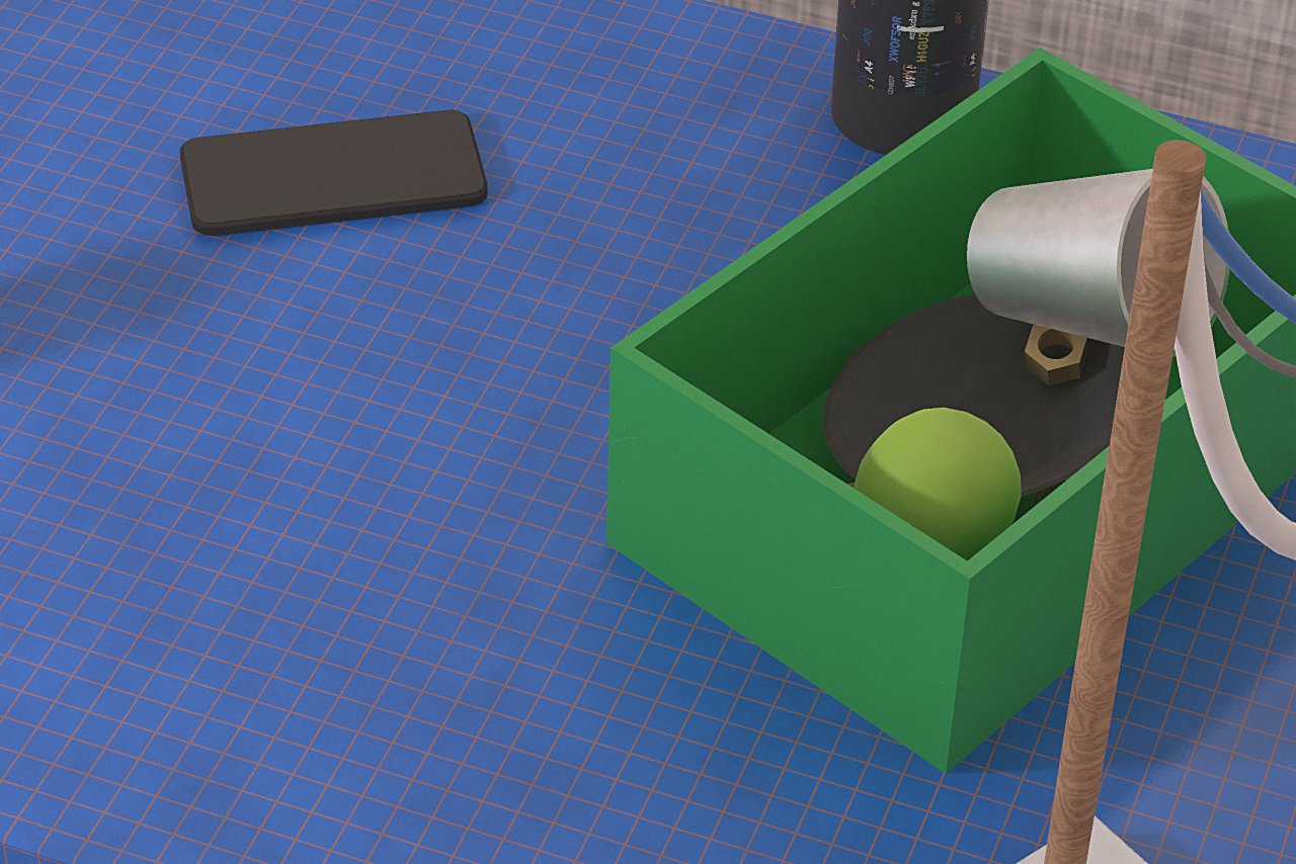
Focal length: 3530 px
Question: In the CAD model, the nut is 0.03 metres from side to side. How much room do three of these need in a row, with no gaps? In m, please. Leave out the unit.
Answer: 0.09

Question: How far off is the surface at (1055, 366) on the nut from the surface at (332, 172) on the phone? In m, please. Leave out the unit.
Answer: 0.44

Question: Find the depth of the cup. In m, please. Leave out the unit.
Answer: 1.71

